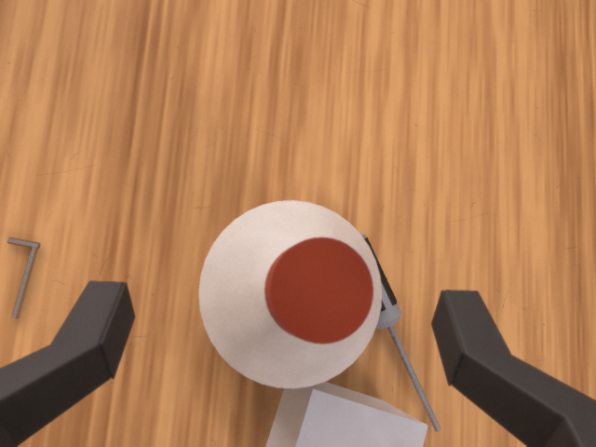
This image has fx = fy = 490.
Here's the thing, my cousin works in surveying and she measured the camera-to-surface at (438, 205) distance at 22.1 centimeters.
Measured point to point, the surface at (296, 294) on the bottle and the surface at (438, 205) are 14.1 centimeters apart.
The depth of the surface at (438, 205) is 22.1 centimeters.
